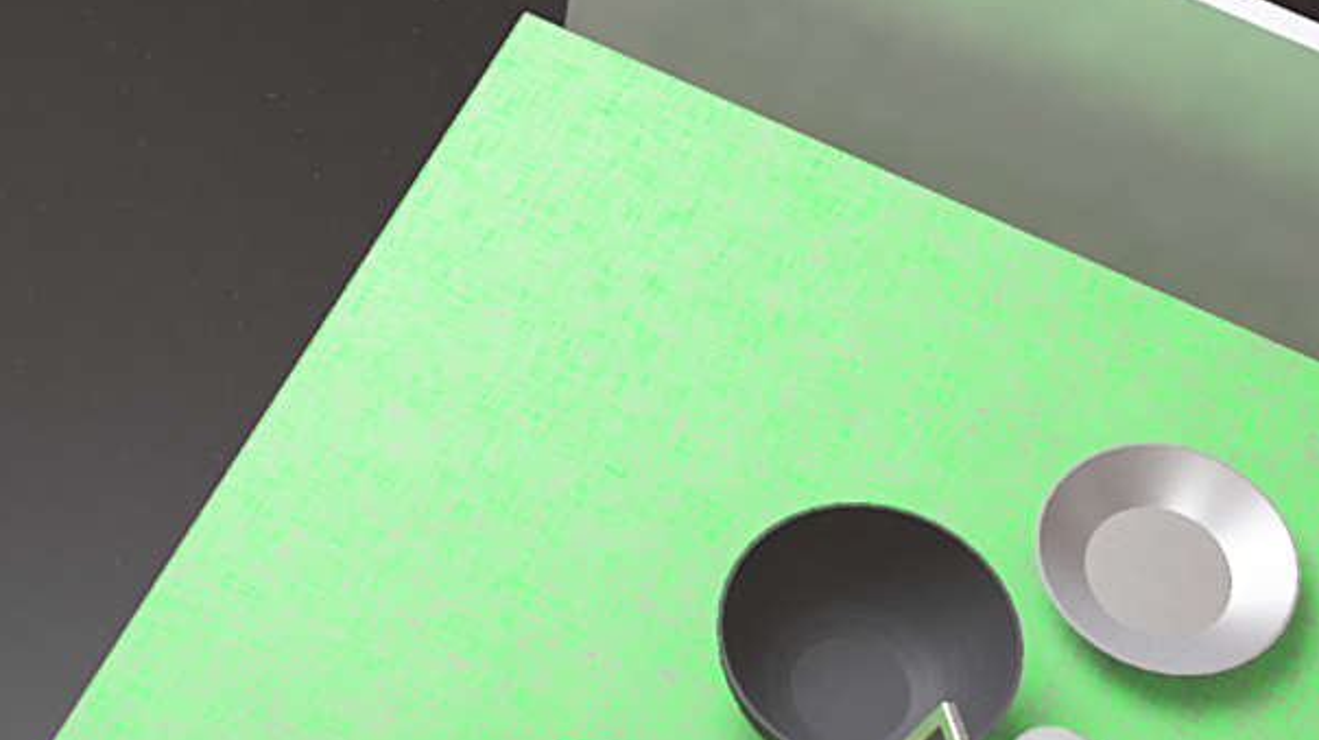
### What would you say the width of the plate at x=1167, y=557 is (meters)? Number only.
0.16

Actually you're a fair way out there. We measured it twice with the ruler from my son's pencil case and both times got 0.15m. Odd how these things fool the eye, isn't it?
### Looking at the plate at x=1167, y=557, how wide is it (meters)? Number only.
0.15

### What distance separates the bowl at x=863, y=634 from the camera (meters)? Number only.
1.86

